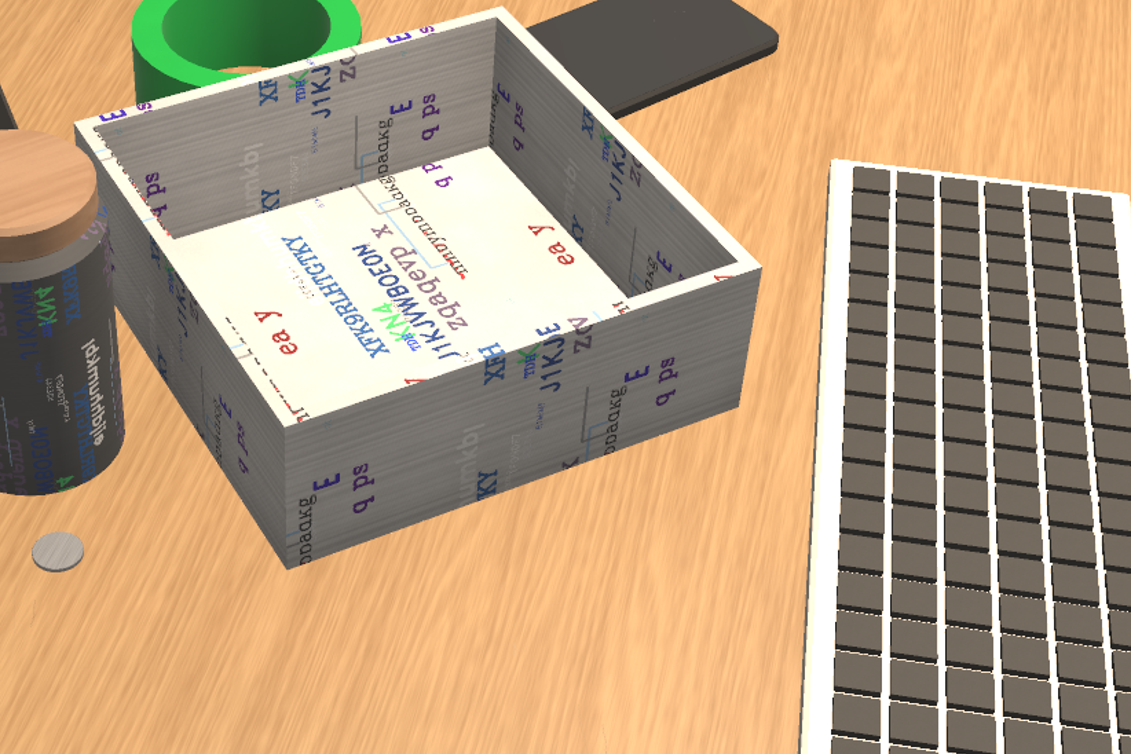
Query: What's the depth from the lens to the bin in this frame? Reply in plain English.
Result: It's roughly 93.7 cm from the lens.
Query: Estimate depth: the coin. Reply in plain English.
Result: About 81.1 cm.
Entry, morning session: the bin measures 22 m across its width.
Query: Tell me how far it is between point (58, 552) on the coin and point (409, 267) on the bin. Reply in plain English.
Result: Looks like 21.1 cm.
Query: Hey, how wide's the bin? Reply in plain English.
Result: 22 m can't be right. It looks like about 21.8 cm.
